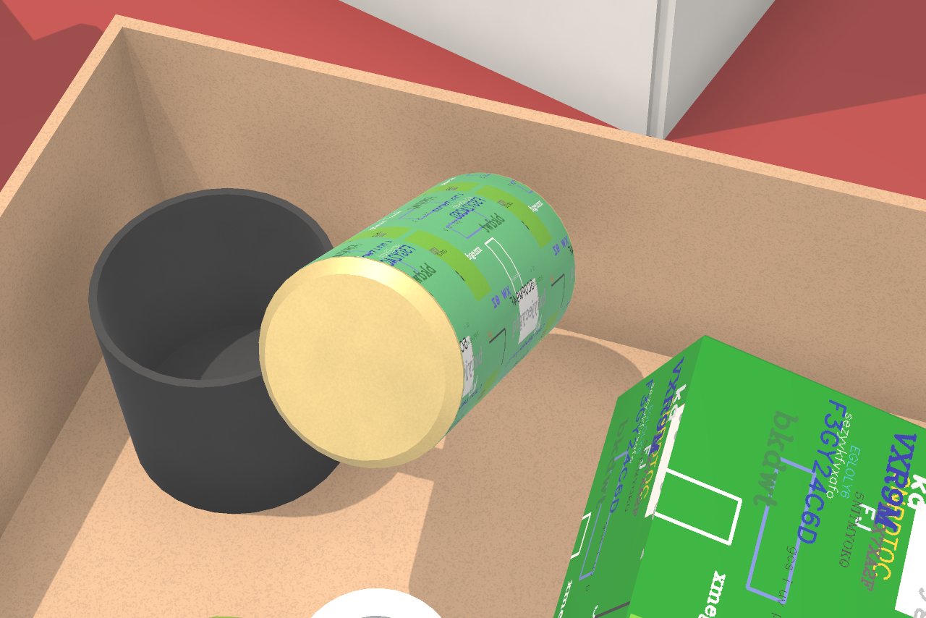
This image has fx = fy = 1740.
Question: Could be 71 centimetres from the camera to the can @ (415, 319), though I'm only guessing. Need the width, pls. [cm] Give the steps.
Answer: Distance from the camera ~ 52.7 cm
Endpoints: (345, 240), (491, 388)
Size in pixels = sqrt((491 - 345)**2 + (388 - 240)**2) = 208 px
Actual size = distance from the camera * size in pixels / focal length = 52.7 * 208 / 1740 = 6.3 cm
